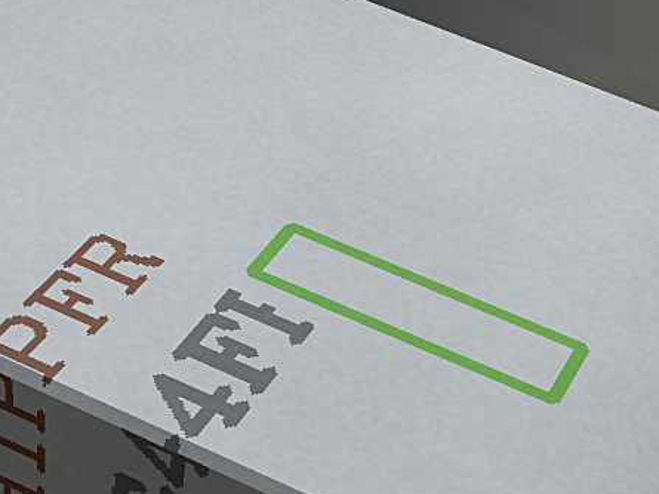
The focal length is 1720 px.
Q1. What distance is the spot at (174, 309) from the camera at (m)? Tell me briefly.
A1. Roughly 0.132 metres from the viewpoint.

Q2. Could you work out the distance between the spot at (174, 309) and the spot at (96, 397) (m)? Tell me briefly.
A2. Somewhere around 0.011 metres.

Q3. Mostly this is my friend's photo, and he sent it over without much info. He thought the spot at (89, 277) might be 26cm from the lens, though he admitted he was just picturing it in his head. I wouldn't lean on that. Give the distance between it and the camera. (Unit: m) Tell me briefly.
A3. 0.134 metres, roughly.

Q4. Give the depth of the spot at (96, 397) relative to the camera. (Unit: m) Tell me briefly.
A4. Close to 0.124 metres.

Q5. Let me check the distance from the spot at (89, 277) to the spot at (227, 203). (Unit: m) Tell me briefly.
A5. My estimate is 0.015 metres.

